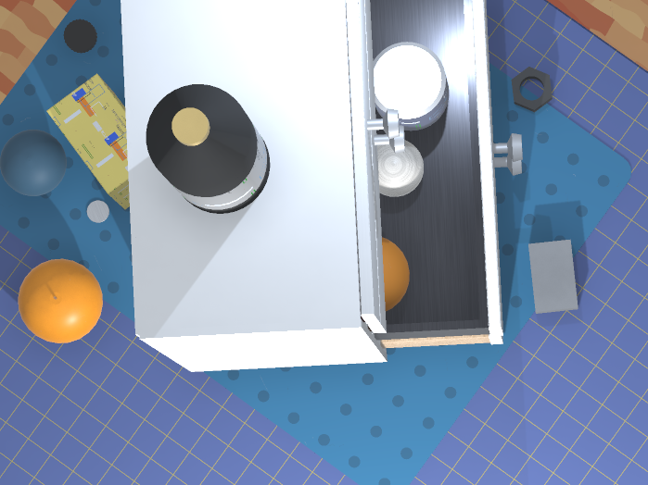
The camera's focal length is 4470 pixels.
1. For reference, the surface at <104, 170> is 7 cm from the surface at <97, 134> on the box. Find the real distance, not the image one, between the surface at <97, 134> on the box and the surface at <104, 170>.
7 cm
